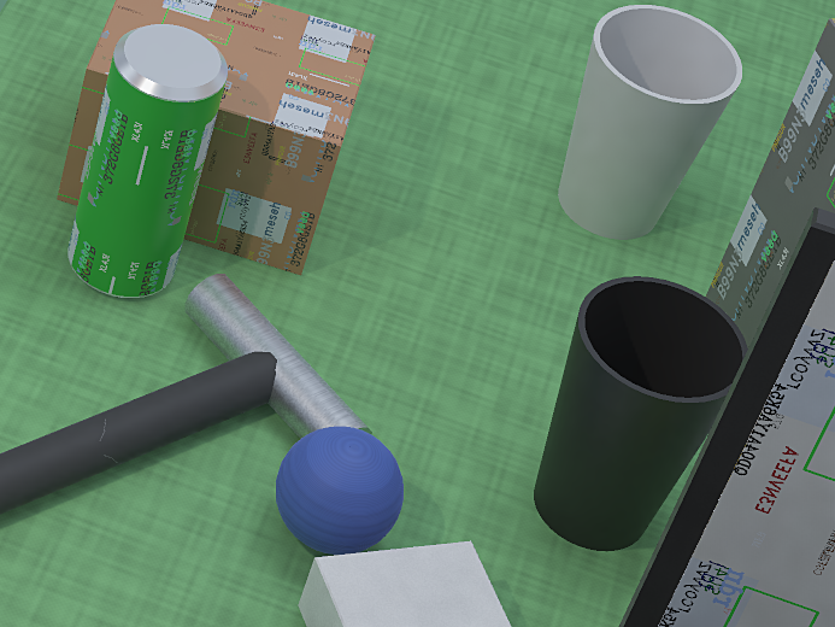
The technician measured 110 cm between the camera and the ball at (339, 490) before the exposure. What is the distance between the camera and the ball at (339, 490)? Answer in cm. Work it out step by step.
Depth = 110.0 cm (your figure)
There's nothing to calculate: the depth is 110.0 cm.
